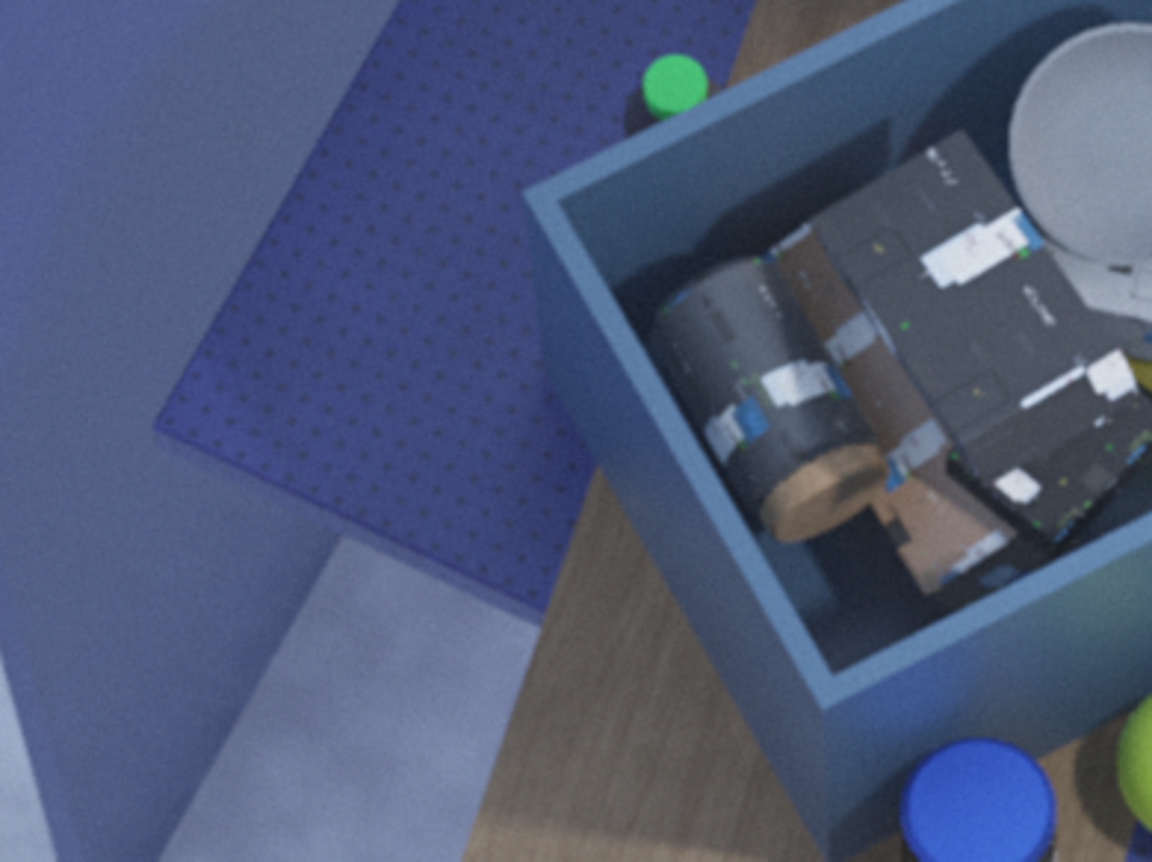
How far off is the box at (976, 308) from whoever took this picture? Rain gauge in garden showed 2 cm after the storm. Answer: Approximately 420 cm.
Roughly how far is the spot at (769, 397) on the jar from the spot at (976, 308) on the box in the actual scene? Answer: Approximately 13 cm.
